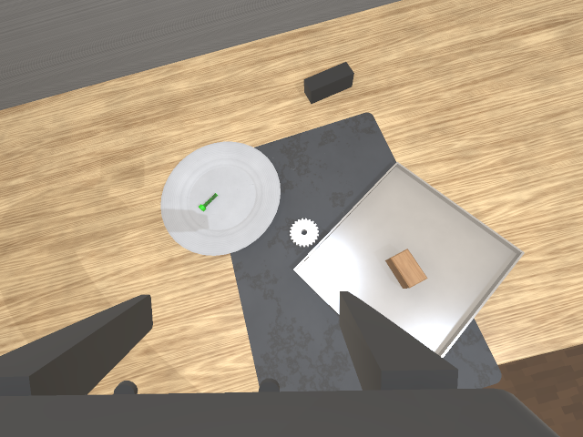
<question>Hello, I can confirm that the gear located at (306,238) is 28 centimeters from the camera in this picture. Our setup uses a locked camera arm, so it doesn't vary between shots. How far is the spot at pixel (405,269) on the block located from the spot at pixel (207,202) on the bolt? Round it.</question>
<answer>It comes to 23 centimeters.</answer>
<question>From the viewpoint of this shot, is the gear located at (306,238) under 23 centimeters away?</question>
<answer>No</answer>
